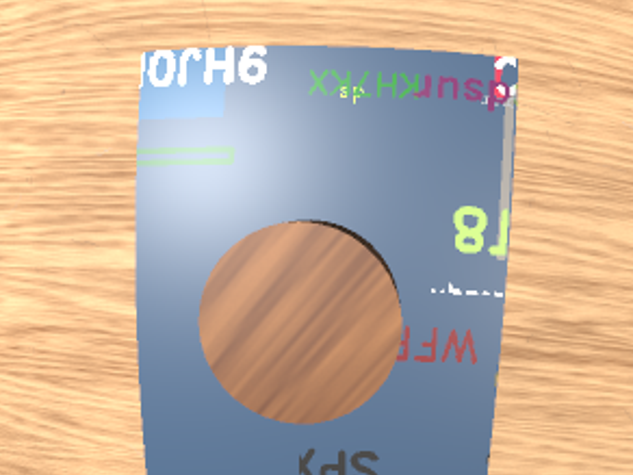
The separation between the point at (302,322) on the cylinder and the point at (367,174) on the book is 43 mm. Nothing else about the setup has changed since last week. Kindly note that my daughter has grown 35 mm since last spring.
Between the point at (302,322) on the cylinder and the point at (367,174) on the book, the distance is 43 mm.
